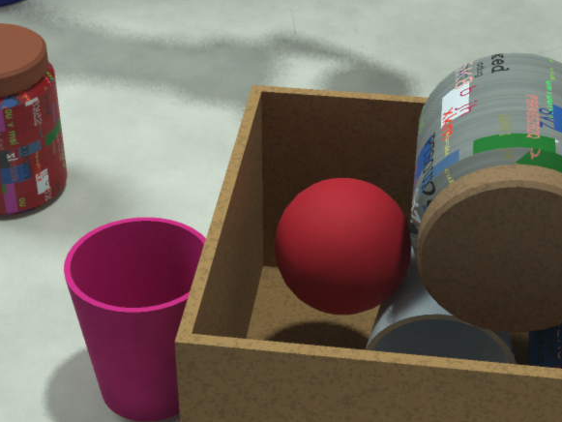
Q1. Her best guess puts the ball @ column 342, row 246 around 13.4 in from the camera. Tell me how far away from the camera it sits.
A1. 22.3 in

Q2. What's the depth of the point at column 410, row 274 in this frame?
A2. 23.9 in

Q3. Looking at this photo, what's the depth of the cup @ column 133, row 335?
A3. 22.5 in

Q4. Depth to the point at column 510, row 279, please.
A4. 20.6 in

